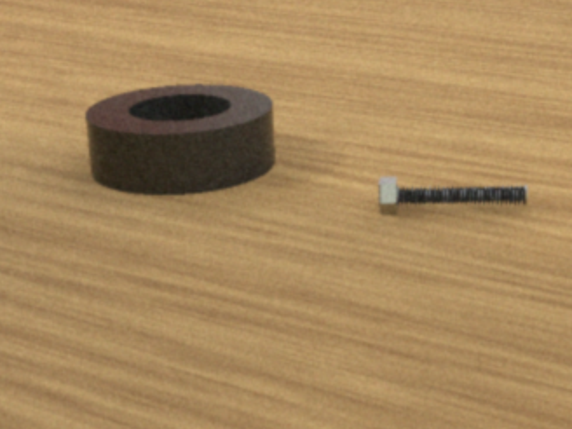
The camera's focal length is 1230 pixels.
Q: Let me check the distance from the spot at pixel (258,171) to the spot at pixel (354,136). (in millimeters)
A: About 50 millimeters apart.
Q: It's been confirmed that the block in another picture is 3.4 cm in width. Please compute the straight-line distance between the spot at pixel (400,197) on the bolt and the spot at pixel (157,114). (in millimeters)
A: I get 99 millimeters.
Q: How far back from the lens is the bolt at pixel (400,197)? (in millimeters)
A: I'd say 341 millimeters.
